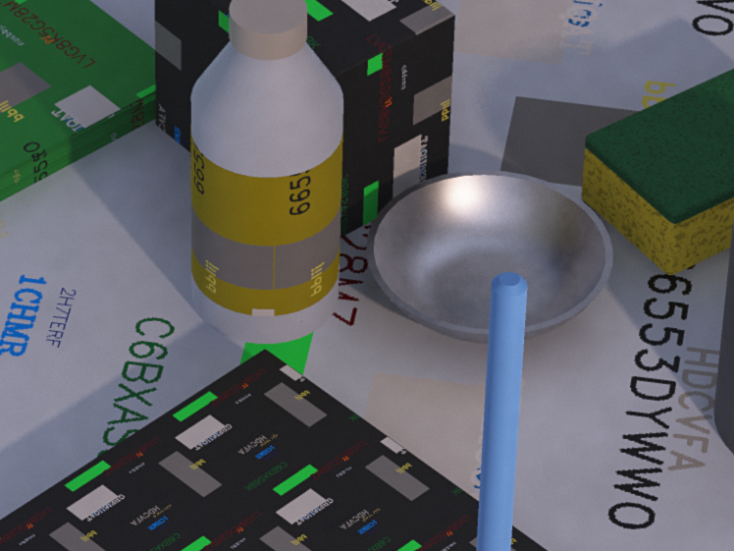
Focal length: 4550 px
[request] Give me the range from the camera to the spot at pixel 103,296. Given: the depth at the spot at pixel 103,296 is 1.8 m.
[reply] 1.8 m
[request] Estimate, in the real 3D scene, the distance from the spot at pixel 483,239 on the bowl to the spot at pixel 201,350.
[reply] 0.13 m
